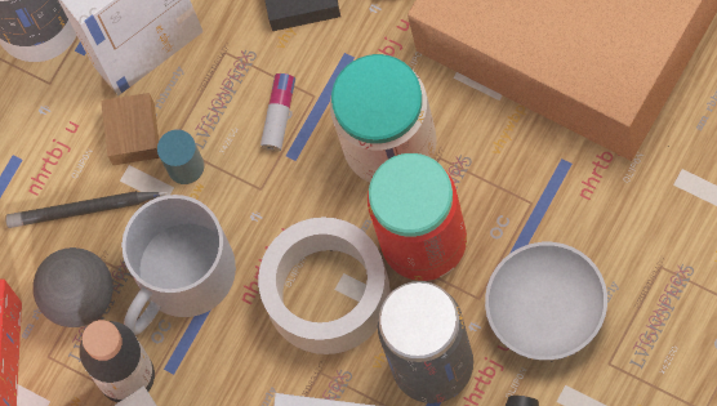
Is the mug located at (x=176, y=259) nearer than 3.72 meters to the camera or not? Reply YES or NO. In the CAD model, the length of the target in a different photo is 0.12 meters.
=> YES
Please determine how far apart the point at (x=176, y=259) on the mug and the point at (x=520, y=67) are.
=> That's roughly 0.34 meters.
